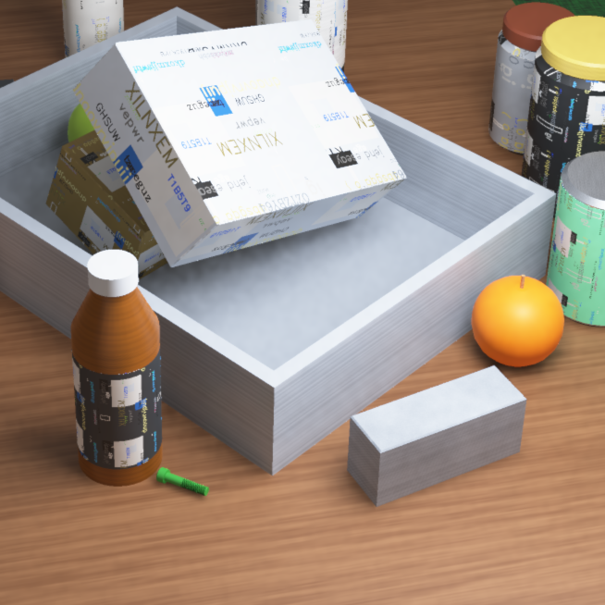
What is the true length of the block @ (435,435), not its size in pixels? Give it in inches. 4.9 inches or so.
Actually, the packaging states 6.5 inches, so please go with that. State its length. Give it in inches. 6.5 inches, as you mentioned.
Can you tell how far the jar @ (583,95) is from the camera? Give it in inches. That's 67.4 inches.
